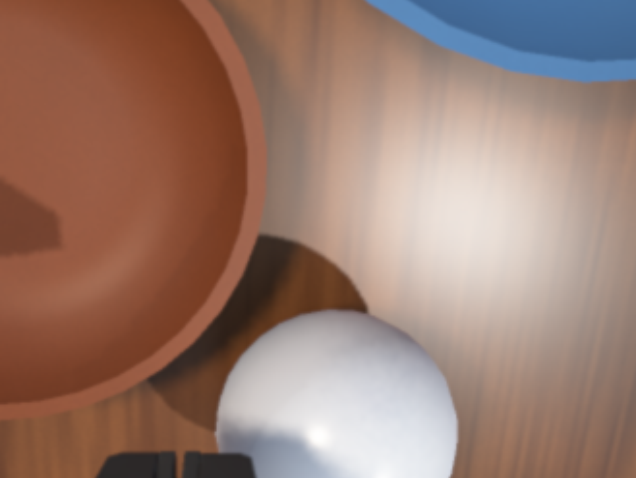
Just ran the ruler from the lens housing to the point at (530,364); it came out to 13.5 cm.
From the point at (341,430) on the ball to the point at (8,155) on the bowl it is 5.1 cm.
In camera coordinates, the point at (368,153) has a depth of 11.6 cm.
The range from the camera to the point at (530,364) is 13.5 cm.
